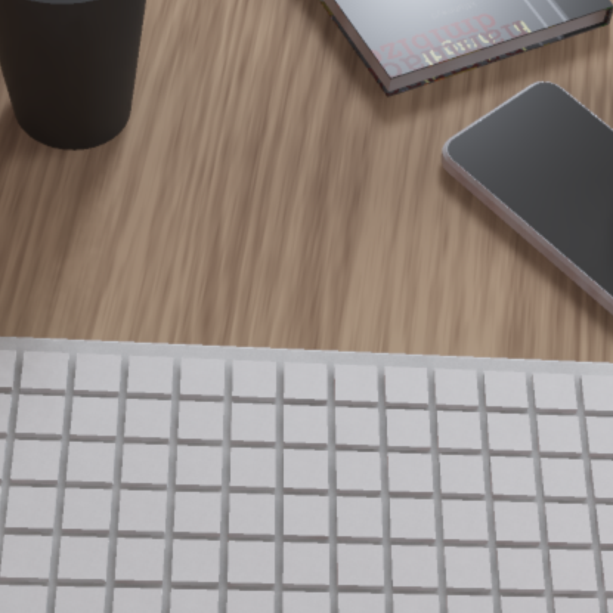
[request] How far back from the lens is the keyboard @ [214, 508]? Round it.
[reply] around 54 centimetres
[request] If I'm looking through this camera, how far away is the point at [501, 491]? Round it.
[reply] around 56 centimetres
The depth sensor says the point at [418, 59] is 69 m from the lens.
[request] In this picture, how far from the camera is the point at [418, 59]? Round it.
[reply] Roughly 69 centimetres. The 69 m figure must have the wrong number or unit.
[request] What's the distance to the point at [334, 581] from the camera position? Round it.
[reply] around 53 centimetres
